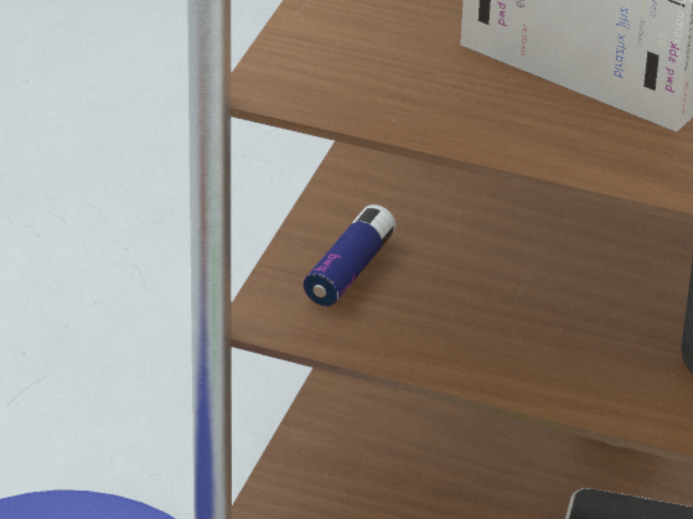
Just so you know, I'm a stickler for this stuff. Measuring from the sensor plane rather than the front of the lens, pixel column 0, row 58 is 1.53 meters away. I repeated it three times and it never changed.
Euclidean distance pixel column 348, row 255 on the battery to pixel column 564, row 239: 0.1 meters.
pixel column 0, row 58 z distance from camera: 1.53 meters.
